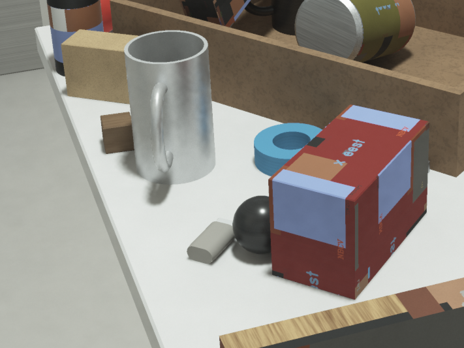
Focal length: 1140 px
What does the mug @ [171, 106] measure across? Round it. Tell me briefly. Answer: Probably around 7 cm.
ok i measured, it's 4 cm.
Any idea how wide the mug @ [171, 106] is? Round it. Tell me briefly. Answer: 4 cm
